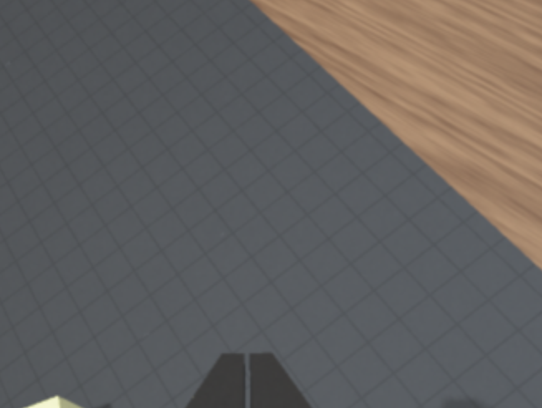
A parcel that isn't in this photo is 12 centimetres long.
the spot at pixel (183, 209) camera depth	26.6 centimetres
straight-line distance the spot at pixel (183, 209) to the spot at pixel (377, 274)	7.7 centimetres
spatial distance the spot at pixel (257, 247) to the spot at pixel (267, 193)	2.2 centimetres
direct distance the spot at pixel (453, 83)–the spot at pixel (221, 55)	9.4 centimetres
